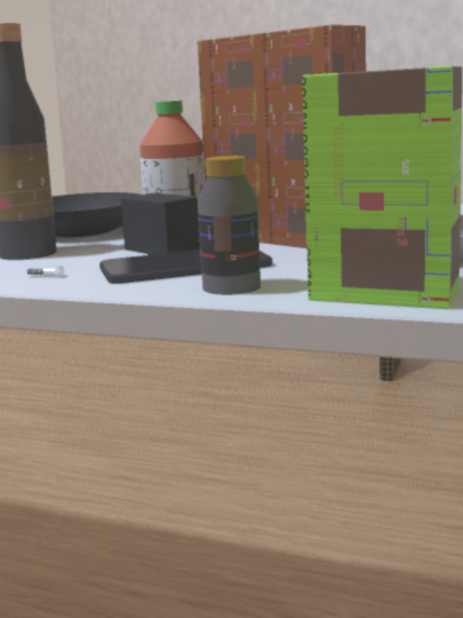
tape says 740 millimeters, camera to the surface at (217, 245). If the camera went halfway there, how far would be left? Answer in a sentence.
It works out to 370 millimeters.
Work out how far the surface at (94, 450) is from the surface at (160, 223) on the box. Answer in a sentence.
I get 1633 millimeters.
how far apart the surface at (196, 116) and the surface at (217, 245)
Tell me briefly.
Straight line: 5169 millimeters.
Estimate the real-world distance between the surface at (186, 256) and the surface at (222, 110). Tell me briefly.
Straight line: 222 millimeters.
